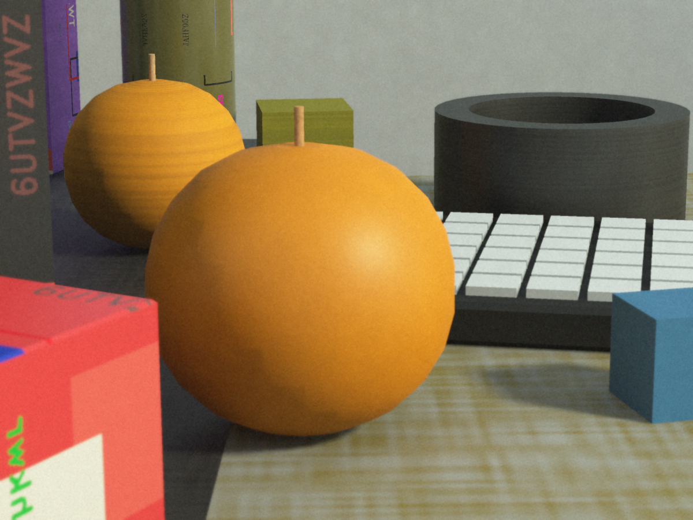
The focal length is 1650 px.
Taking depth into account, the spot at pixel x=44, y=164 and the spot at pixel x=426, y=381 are 5.3 in apart.
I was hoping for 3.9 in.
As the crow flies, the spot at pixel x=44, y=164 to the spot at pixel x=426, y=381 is 5.3 in.
